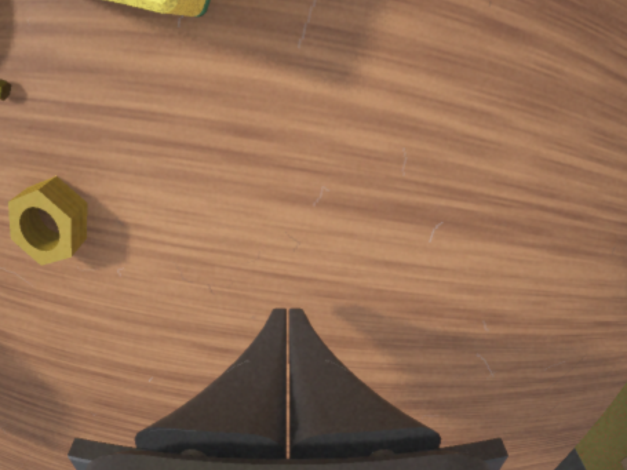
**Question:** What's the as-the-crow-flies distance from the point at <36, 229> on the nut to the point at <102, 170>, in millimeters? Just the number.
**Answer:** 36

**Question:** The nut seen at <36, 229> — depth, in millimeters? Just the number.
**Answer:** 128

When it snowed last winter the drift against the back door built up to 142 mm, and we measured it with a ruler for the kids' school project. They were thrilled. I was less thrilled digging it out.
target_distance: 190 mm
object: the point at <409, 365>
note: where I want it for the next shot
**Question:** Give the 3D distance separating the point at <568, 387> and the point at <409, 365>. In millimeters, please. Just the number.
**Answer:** 109

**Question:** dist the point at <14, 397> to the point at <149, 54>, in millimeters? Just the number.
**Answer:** 201

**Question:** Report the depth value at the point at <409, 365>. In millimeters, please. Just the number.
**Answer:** 174

